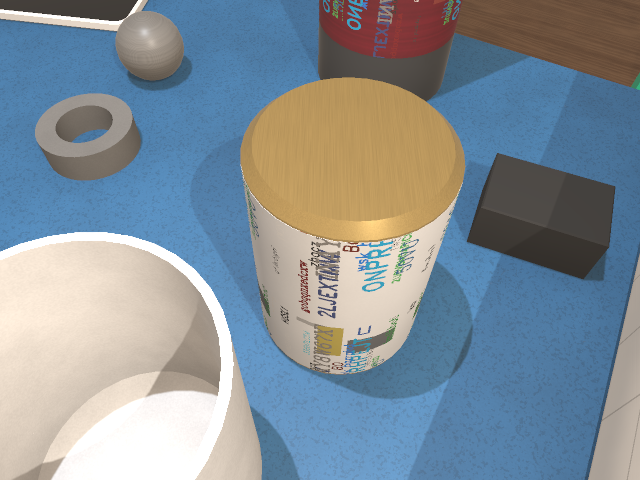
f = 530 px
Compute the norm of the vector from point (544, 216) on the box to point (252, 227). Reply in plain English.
I'd say 151 mm.

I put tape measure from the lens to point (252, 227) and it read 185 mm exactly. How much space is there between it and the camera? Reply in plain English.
You said it's 185 mm.

